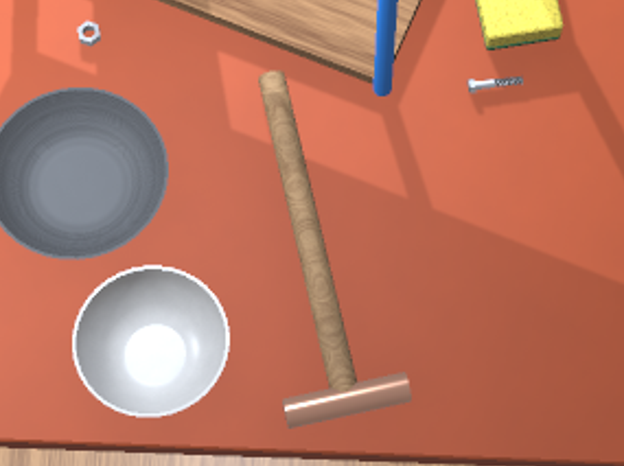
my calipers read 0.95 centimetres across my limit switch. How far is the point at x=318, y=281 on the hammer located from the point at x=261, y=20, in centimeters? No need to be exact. ~26 centimetres
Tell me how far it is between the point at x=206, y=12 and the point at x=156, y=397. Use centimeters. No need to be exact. ~37 centimetres
